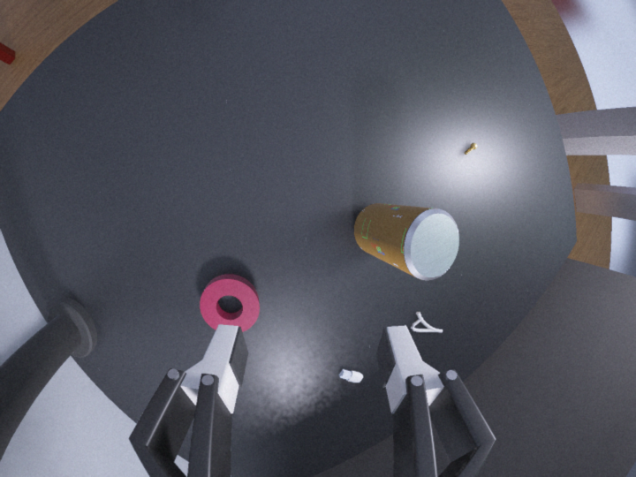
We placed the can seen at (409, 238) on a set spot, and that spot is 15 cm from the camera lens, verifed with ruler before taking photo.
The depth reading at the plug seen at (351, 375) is 25.5 cm.
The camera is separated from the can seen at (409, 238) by 15 cm.
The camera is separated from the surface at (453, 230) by 15.7 cm.
